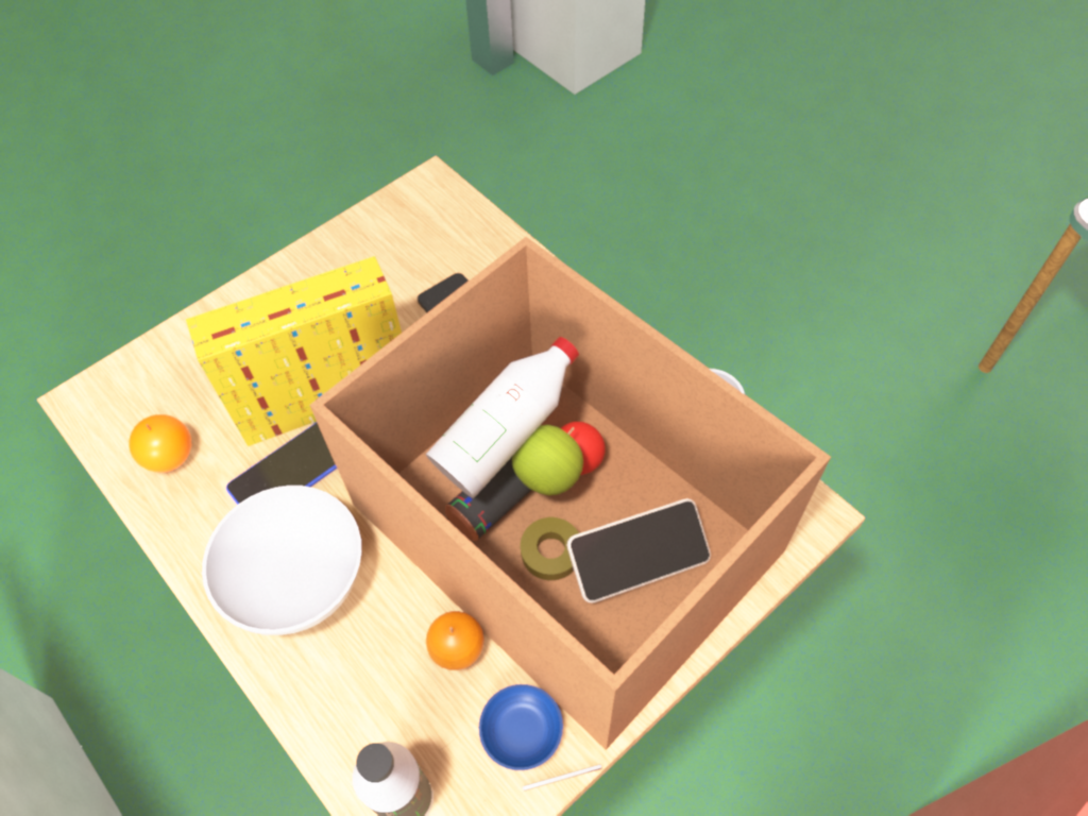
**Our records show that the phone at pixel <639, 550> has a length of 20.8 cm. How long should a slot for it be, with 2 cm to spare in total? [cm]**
22.8 cm

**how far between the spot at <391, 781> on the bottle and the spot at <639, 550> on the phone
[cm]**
about 49.8 cm

